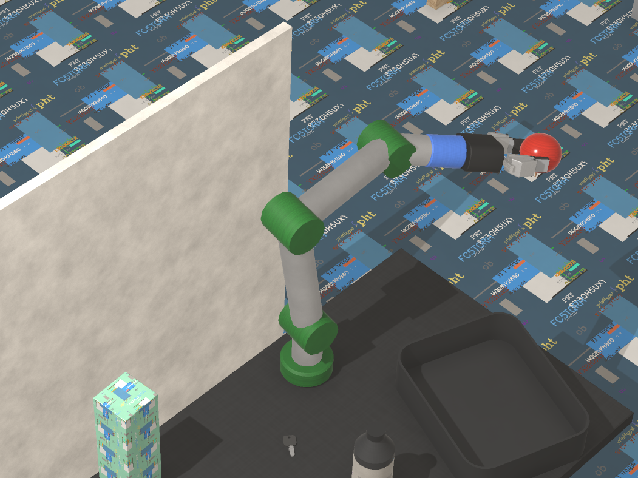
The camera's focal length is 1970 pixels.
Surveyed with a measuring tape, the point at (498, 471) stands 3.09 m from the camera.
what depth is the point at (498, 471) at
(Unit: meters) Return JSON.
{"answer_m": 3.09}
